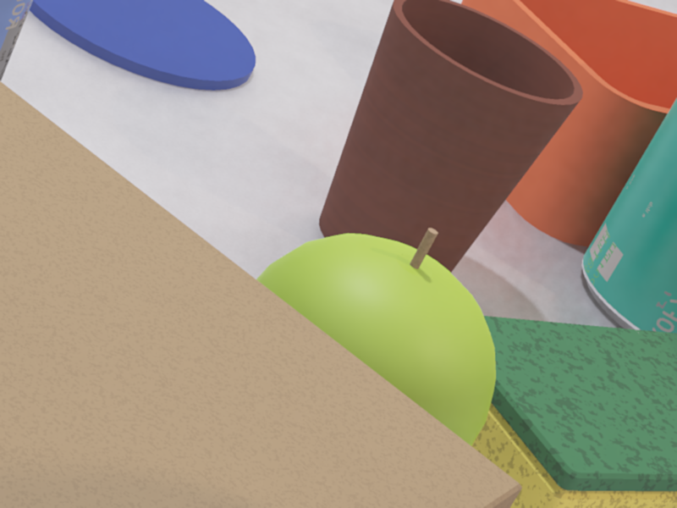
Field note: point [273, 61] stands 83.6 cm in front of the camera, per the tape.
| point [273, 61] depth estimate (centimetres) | 83.6 |
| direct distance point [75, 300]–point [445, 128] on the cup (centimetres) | 24.5 |
